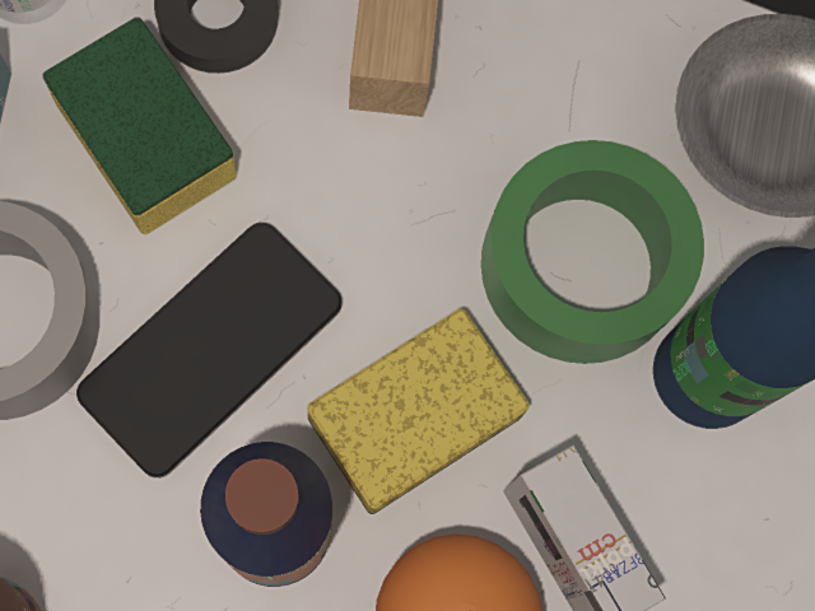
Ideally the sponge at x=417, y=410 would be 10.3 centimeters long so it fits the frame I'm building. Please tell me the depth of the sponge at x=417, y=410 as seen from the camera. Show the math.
Actual size ~ 9.8 cm
Opposite edges: (336, 461), (497, 358)
Size in the image = sqrt((497 - 336)**2 + (461 - 358)**2) = 191 px
Focal length ~ 1390 px
Depth = focal length * actual size / size in the image = 1390 * 9.8 / 191 = 71.3 cm
